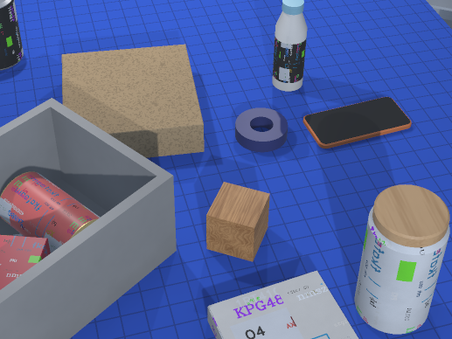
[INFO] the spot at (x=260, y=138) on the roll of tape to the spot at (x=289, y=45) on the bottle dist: 148 mm.
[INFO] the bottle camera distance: 1123 mm.
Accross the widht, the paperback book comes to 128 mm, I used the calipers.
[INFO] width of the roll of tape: 69 mm.
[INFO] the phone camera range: 1109 mm.
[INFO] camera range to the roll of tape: 1059 mm.
